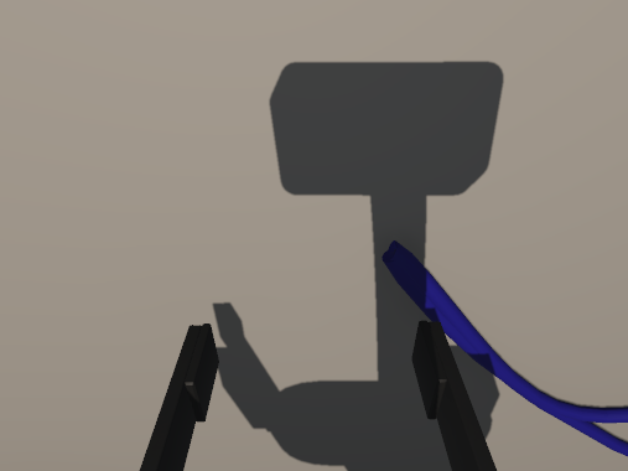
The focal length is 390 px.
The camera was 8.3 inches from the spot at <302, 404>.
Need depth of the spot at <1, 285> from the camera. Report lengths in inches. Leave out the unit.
6.3
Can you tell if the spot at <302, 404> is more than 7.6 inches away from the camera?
yep
